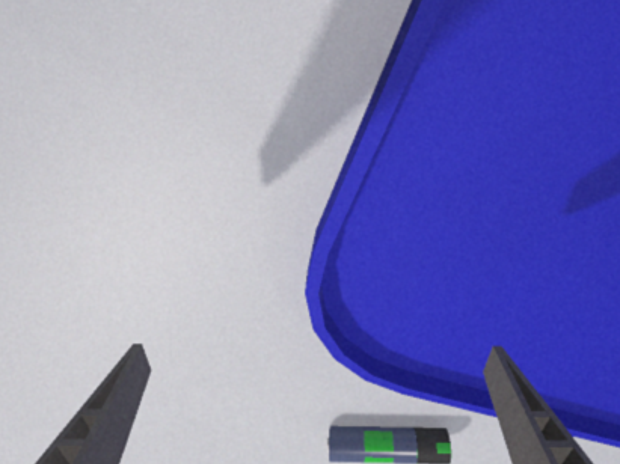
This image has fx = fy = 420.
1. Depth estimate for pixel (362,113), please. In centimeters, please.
12.9 cm
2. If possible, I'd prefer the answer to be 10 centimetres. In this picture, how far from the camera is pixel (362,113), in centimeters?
12.9 cm
